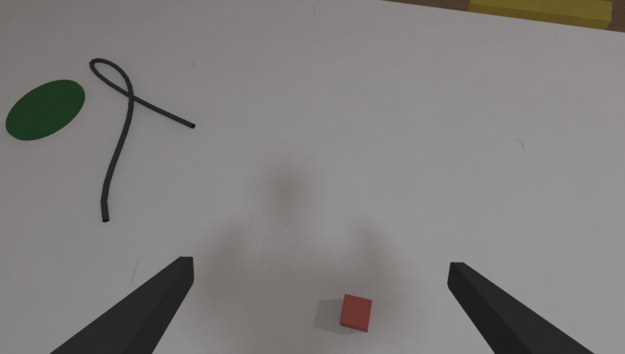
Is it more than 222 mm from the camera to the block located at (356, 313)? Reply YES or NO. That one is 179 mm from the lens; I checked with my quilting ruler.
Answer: NO.
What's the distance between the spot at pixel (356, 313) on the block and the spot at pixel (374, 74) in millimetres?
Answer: About 199 mm.
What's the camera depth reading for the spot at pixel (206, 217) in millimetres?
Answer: About 239 mm.
